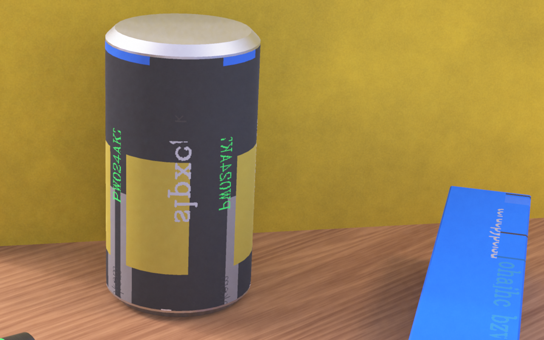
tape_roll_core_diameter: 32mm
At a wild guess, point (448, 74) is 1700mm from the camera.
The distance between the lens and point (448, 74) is 607mm.
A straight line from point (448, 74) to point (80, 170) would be 192mm long.
